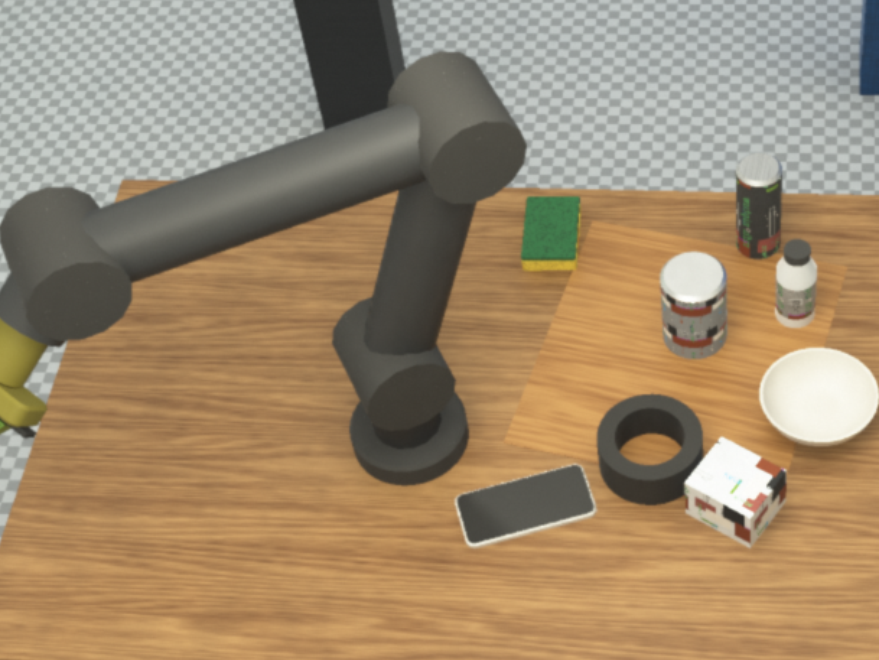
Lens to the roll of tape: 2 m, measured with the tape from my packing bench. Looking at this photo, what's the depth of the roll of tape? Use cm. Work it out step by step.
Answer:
Distance = 200.0 cm, as given
So the depth is 200.0 cm.
